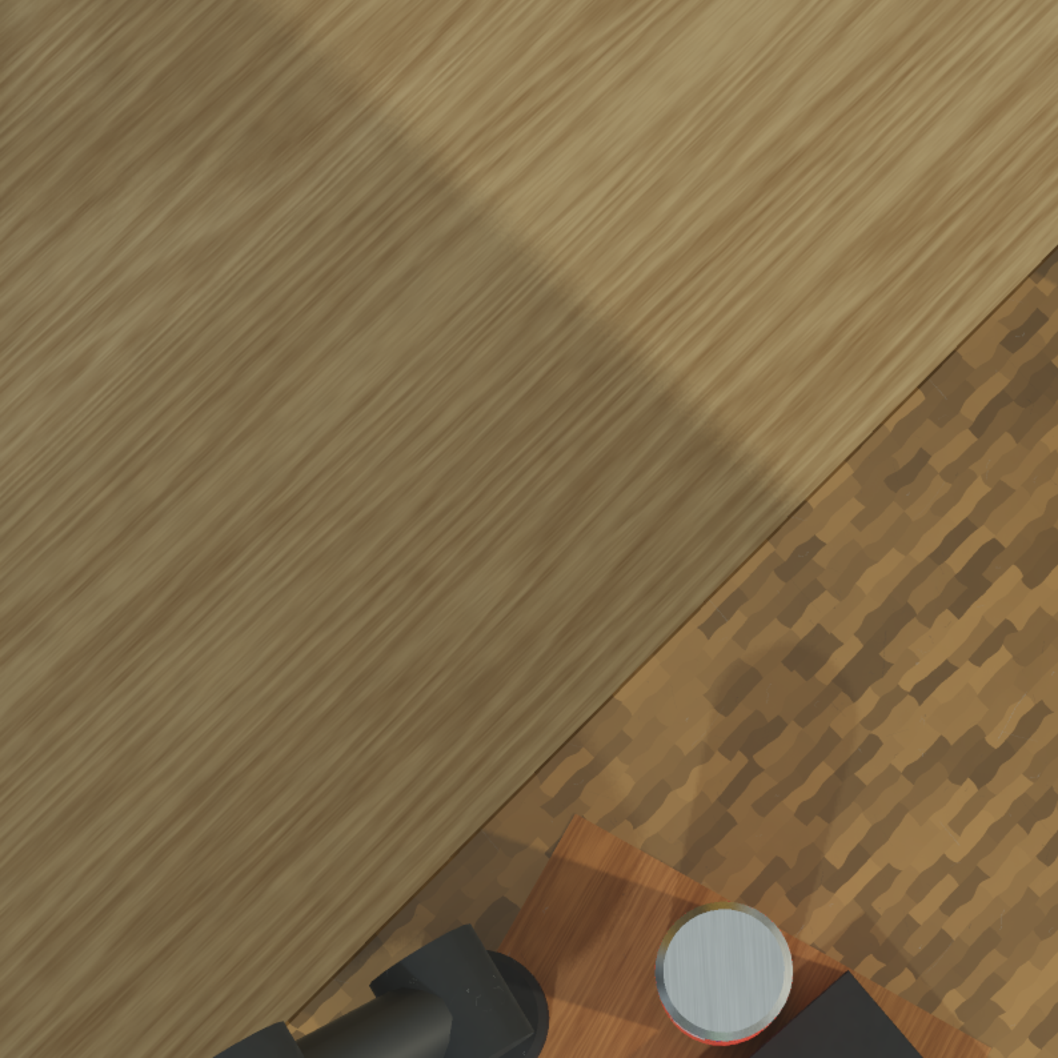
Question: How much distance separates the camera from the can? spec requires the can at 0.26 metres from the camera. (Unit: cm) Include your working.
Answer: Real size ≈ 6.5 cm
Opposite edges: (663, 1003), (786, 941)
Apparent size = √((786 - 663)² + (1003 - 941)²) = 138 px
Focal length ≈ 2920 px
Depth = focal length · real size / apparent size = 2920 · 6.5 / 138 = 137.5 cm
